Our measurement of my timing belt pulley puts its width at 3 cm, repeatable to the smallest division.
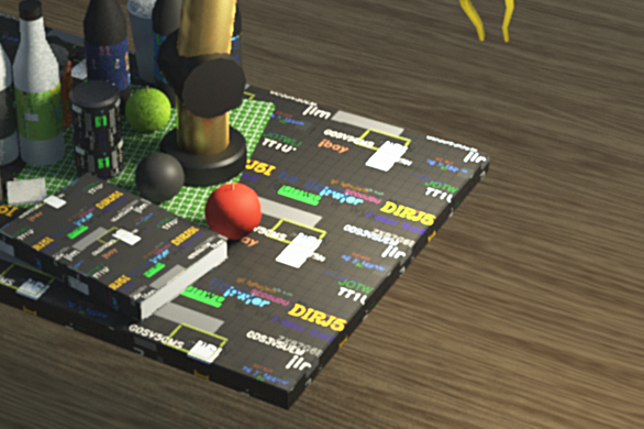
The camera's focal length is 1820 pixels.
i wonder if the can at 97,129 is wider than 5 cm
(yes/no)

yes

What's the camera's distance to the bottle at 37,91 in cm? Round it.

240

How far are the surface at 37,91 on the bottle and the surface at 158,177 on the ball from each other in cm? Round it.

20

